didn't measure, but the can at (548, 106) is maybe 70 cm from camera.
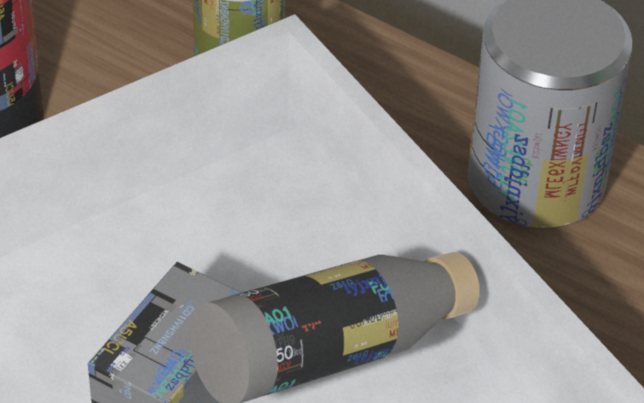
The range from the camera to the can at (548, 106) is 99.1 cm.
